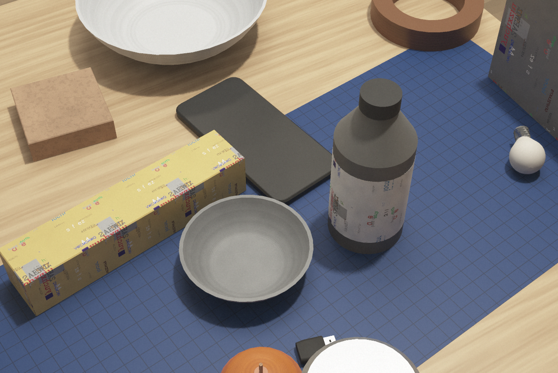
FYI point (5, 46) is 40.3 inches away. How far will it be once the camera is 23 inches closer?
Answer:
17.3 inches
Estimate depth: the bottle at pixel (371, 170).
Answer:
28.6 inches
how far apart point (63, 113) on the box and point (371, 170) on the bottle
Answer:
14.4 inches
